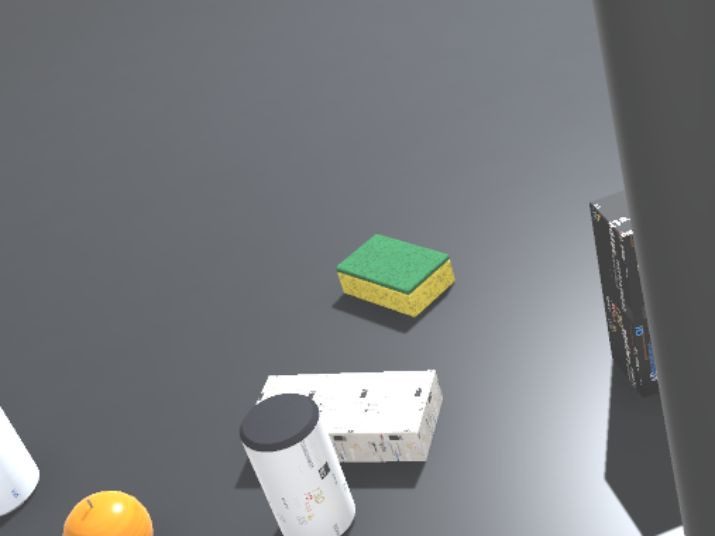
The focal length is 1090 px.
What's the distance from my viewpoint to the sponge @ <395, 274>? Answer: around 113.7 centimetres
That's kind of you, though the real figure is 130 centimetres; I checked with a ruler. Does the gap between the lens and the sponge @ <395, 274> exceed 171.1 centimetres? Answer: no
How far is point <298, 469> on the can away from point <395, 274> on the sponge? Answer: around 38.7 centimetres
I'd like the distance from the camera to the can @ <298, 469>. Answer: around 97.6 centimetres
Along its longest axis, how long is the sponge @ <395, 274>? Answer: around 13.3 centimetres
